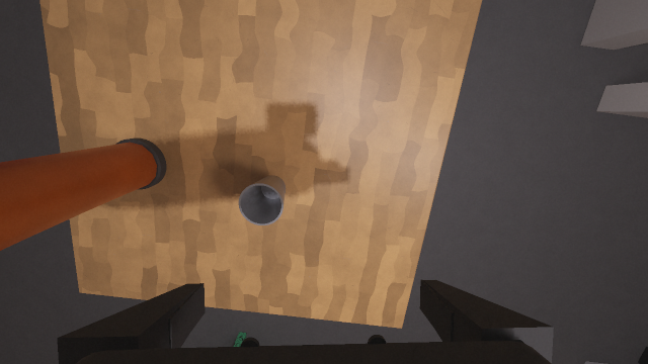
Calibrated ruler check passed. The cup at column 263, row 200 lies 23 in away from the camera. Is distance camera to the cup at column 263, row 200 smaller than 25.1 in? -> yep
